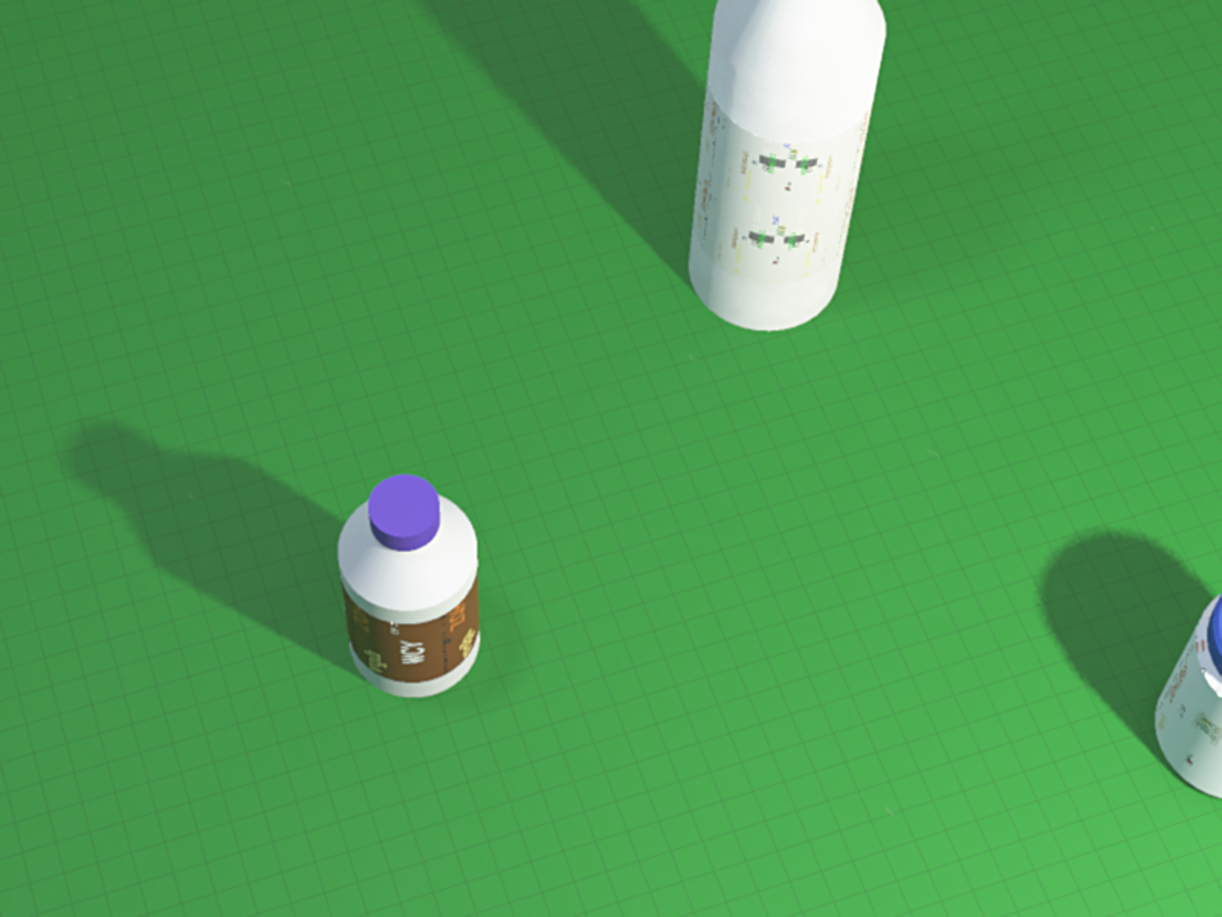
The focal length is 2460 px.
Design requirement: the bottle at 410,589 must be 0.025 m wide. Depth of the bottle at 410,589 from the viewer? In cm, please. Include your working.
True span ~ 5.8 cm
Edges: (343, 590), (477, 581)
Span in pixels = sqrt((477 - 343)**2 + (590 - 581)**2) = 134 px
Distance from the camera = focal length * true span / span in pixels = 2460 * 5.8 / 134 = 106.5 cm
